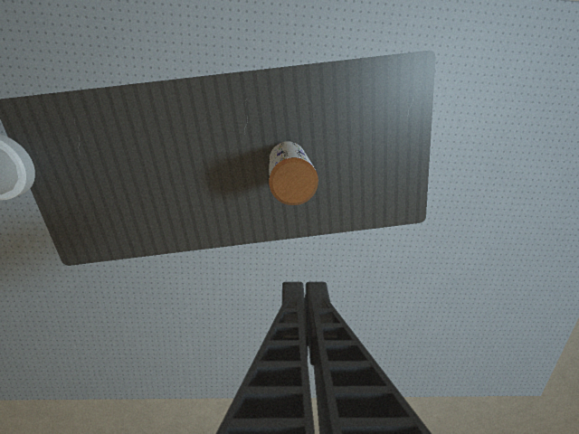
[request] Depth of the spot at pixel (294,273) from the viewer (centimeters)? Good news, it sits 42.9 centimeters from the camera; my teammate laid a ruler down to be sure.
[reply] 42.9
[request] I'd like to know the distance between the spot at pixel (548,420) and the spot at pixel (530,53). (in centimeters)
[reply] 207.6
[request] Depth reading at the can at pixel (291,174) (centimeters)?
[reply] 26.6
